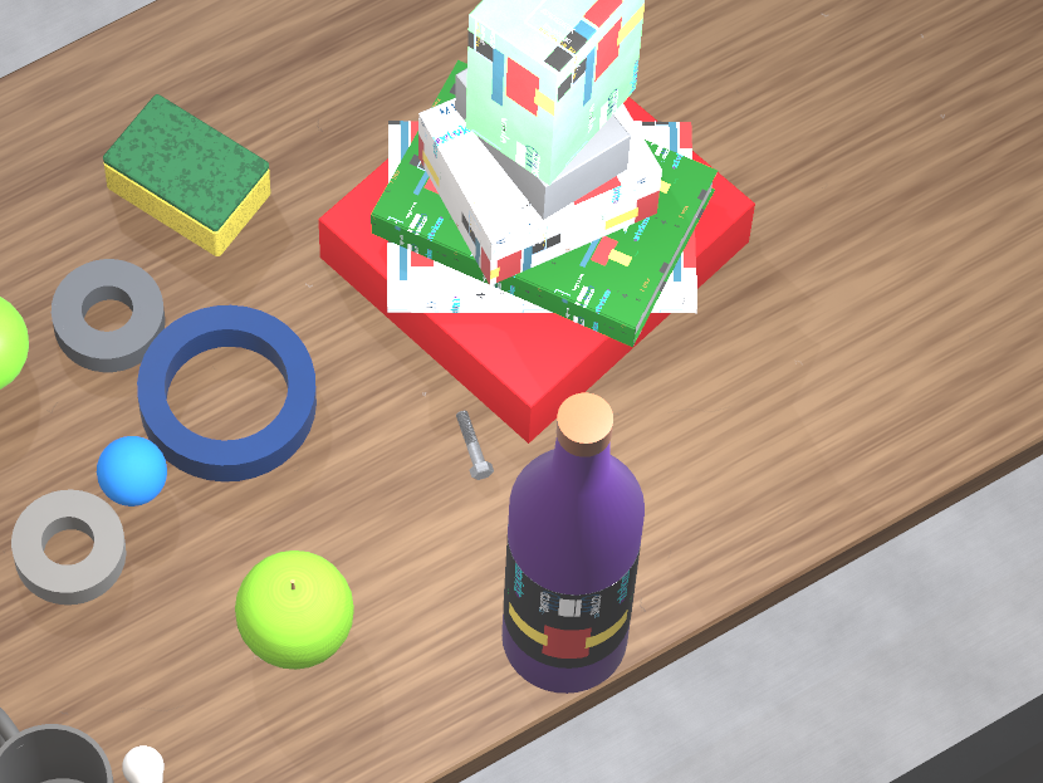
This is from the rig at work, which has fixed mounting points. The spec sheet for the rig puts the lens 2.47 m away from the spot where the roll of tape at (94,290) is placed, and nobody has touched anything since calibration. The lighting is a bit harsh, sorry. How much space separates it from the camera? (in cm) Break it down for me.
Distance from the camera ≈ 247.0 cm, as given
There's nothing to calculate: the depth is 247.0 cm.
